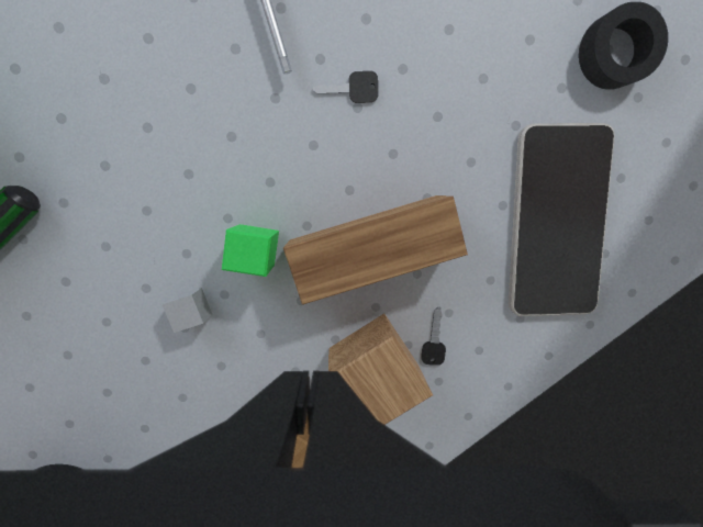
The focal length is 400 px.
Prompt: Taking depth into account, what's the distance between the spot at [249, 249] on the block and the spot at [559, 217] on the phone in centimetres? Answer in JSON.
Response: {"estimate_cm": 23.6}

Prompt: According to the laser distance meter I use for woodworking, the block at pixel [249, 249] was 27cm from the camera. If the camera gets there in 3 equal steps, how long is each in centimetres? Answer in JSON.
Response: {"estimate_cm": 9}

